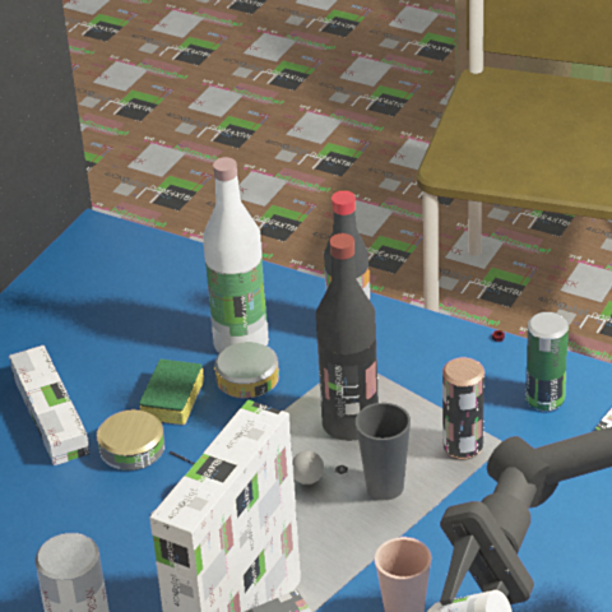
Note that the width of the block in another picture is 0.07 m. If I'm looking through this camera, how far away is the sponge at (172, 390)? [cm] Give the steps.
Physical size ~ 6.8 cm
Edge pixels: (150, 378), (194, 398)
Size in pixels = sqrt((194 - 150)**2 + (398 - 378)**2) = 48 px
Focal length ~ 1980 px
Distance = focal length * physical size / size in pixels = 1980 * 6.8 / 48 = 280.5 cm
